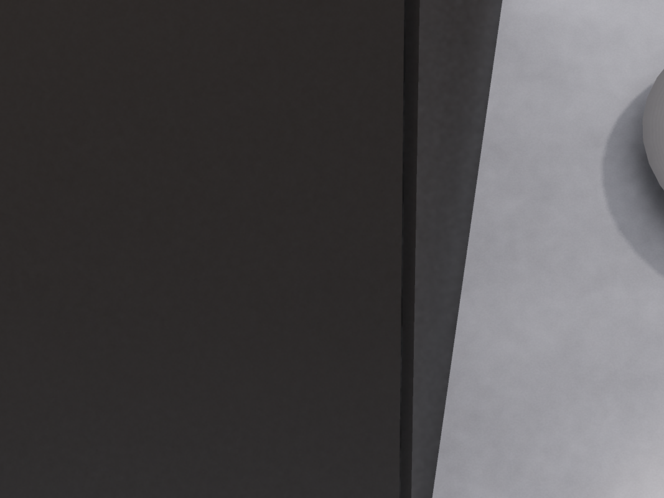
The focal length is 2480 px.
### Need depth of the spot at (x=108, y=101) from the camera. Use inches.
Roughly 26 in from the viewpoint.

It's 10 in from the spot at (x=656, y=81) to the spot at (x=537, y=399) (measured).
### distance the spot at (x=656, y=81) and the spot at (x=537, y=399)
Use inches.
10 in, going by the figure you gave.

